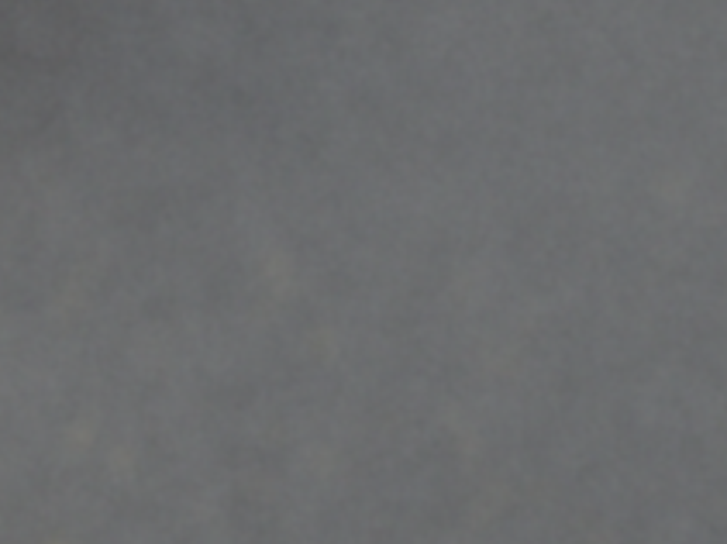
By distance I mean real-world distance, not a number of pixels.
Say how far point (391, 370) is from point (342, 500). about 26 mm
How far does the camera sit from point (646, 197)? about 138 mm
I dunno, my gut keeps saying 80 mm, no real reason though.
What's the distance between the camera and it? about 138 mm
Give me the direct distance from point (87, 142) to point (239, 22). about 30 mm
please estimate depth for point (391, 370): about 132 mm
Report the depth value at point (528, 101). about 132 mm
